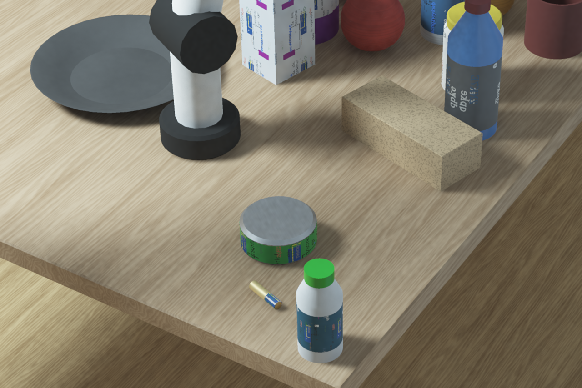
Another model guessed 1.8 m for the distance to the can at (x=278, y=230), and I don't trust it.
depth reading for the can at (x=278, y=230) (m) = 1.7
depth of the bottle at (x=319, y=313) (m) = 1.5
